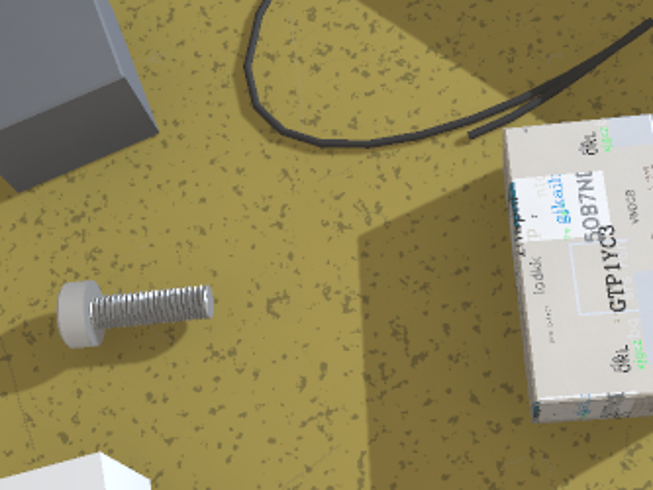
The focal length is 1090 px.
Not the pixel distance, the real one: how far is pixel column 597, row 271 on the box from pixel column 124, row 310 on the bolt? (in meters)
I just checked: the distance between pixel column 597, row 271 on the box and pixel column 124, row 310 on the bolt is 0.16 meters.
0.16 m
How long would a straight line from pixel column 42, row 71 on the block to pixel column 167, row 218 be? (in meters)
About 0.07 m
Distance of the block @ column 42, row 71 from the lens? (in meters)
About 0.385 m
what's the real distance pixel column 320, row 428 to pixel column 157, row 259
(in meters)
About 0.088 m
